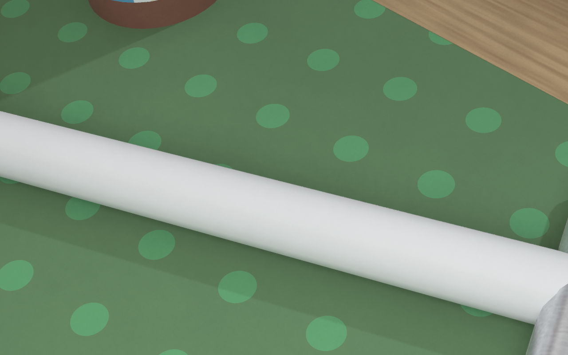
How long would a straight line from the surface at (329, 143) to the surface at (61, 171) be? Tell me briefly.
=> Just about 4 in.
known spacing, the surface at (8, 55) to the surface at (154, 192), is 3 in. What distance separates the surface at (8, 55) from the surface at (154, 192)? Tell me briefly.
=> It comes to 3 in.
